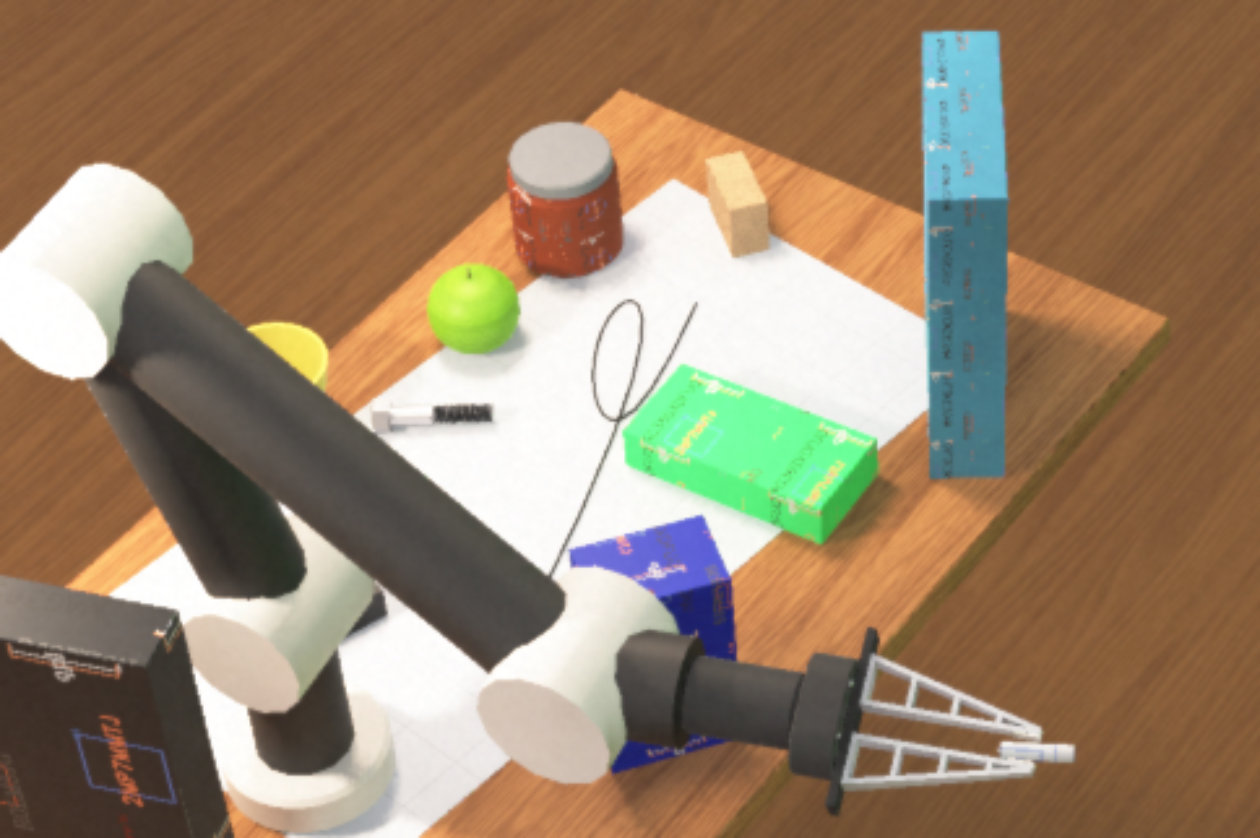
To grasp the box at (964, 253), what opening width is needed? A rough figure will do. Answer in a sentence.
In reality, the box at (964, 253) is 6 cm wide.

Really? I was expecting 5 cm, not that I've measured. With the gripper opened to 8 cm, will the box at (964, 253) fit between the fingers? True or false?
true

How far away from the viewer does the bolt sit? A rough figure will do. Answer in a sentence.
Along the camera's viewing axis, the bolt is 256 cm out.

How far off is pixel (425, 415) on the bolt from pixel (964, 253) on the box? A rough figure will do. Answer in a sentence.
Pixel (964, 253) on the box and pixel (425, 415) on the bolt are 47 cm apart.

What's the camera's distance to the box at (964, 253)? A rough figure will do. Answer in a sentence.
The distance from the camera to the box at (964, 253) is 236 cm.

